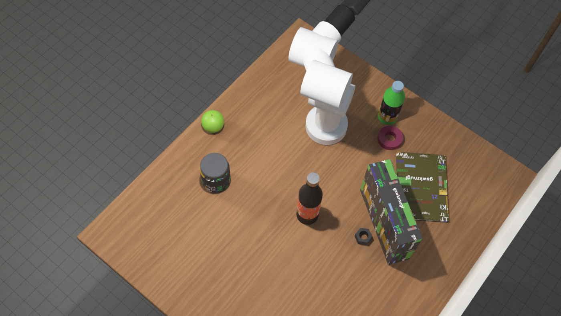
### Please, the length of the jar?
Approx. 0.11 meters

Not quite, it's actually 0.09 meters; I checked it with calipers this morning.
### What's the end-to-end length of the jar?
0.09 meters

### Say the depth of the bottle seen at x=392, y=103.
Approx. 1.45 meters

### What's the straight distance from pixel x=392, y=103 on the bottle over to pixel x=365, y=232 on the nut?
Approx. 0.29 meters

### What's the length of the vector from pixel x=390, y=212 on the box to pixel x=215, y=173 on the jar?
Approx. 0.37 meters

